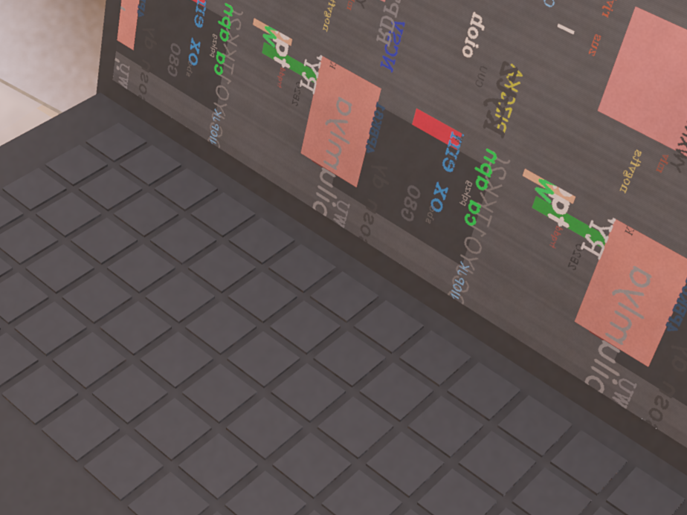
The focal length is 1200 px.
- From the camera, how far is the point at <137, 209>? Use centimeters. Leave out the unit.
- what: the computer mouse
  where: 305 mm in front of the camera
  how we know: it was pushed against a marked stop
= 41.9
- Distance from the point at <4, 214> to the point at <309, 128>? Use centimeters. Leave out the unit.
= 11
